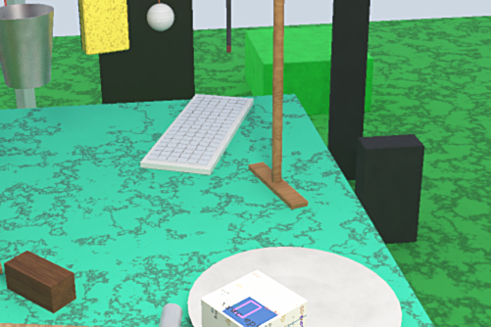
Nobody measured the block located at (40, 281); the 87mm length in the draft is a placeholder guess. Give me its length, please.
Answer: 108mm.
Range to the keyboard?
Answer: 1487mm.
